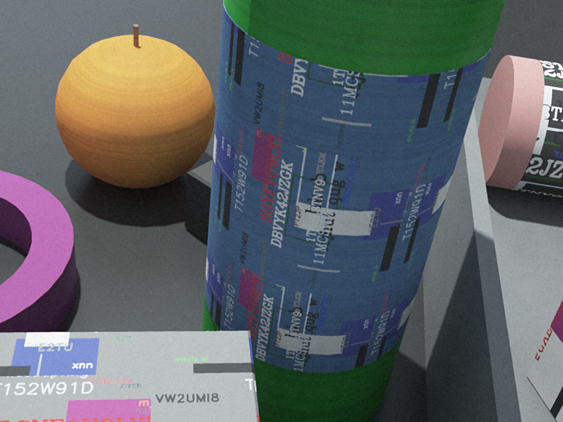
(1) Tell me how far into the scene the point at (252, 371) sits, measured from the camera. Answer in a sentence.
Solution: Measured from the camera, the point at (252, 371) is 210 mm away.
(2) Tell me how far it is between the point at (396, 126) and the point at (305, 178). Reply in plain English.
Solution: Straight-line distance, the point at (396, 126) to the point at (305, 178): 29 mm.
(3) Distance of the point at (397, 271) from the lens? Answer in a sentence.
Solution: Relative to the camera, the point at (397, 271) sits at a depth of 228 mm.
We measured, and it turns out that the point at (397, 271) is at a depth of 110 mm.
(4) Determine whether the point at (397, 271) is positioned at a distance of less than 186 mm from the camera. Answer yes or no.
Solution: yes
